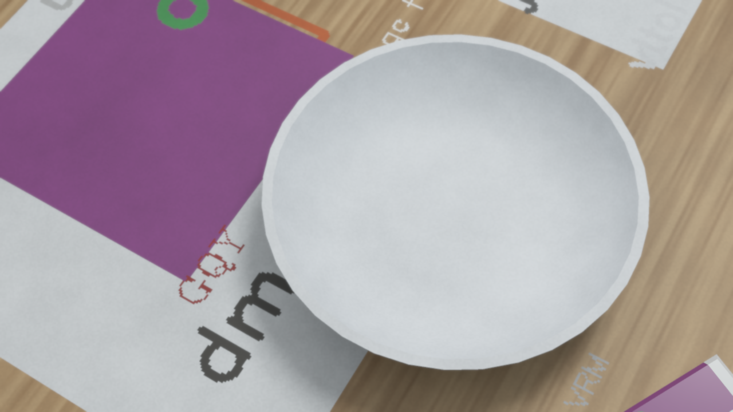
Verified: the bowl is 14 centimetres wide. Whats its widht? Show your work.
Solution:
True size ≈ 14.0 cm (your figure)
Answer: 14.0 cm
